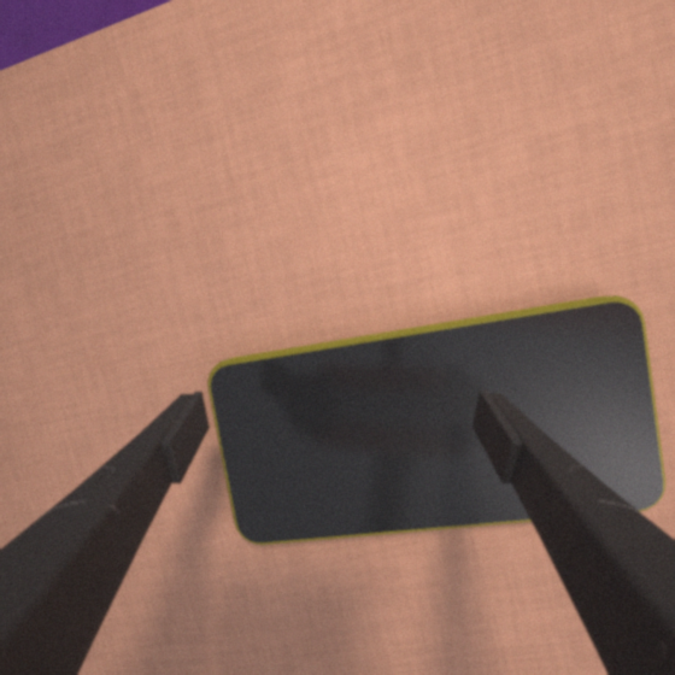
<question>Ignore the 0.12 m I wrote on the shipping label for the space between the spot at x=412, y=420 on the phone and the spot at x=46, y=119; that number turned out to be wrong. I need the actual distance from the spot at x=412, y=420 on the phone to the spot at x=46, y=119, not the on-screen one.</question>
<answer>Approx. 0.175 m.</answer>
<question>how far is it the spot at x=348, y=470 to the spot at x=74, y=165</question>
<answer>Approx. 0.152 m.</answer>
